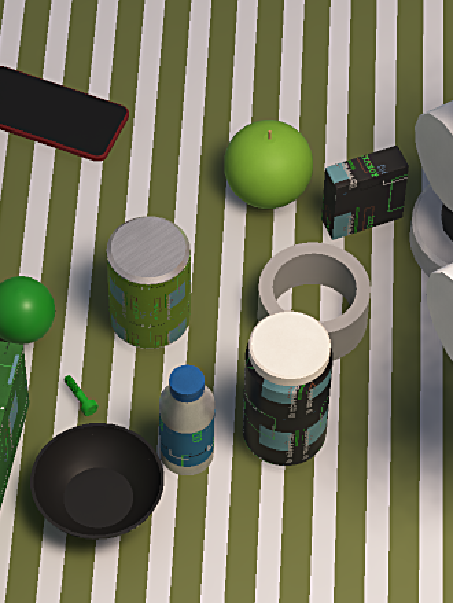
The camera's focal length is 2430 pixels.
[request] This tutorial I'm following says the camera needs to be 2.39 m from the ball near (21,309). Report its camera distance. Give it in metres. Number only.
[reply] 2.17
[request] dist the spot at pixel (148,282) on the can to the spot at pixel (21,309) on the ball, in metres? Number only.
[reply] 0.13
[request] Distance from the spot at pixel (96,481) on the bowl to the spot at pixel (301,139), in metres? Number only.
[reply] 0.39
